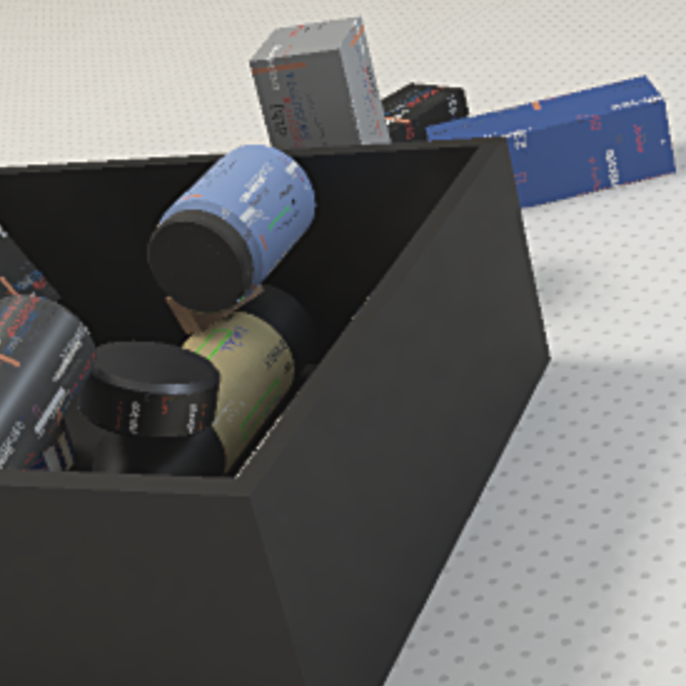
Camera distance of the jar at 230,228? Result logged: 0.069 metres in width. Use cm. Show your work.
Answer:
Actual size ≈ 6.9 cm, as given
Edge pixels: (192, 190), (270, 267)
Size in pixels = √((270 - 192)² + (267 - 190)²) = 110 px
Focal length ≈ 1610 px
Distance from the camera = focal length × actual size / size in pixels = 1610 × 6.9 / 110 = 101.0 cm
